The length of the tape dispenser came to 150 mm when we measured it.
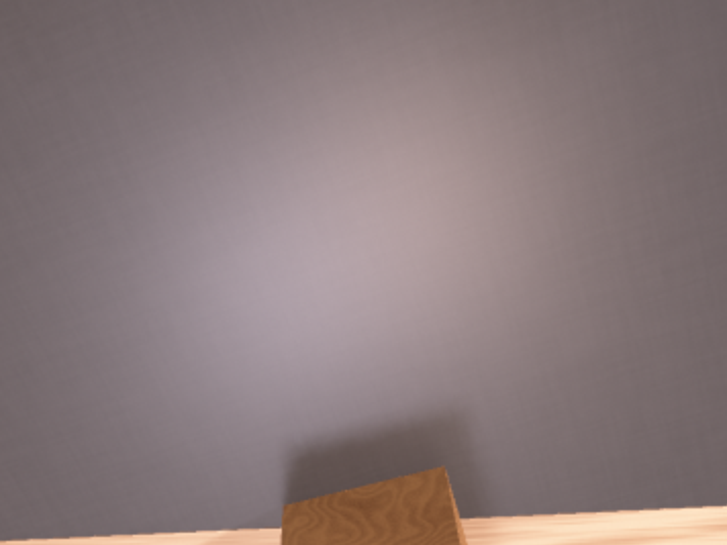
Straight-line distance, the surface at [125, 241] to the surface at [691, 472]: 150 mm.
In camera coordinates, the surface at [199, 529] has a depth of 243 mm.
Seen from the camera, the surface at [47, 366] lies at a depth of 223 mm.
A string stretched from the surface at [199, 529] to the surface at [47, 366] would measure 59 mm.
